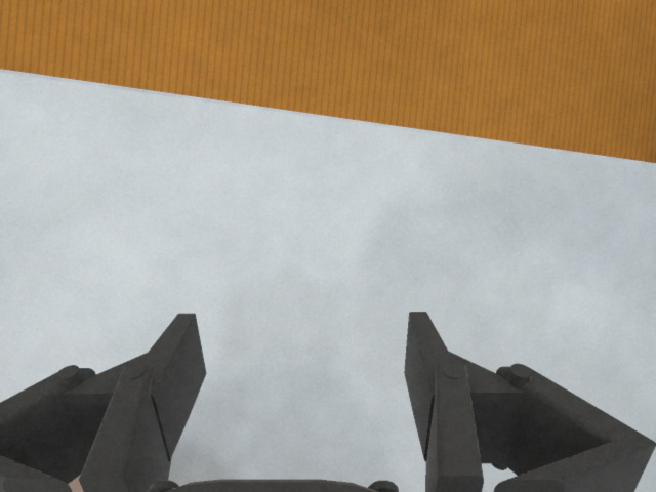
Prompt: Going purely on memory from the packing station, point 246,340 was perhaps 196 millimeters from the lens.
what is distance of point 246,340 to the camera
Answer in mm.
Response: Roughly 184 millimeters.

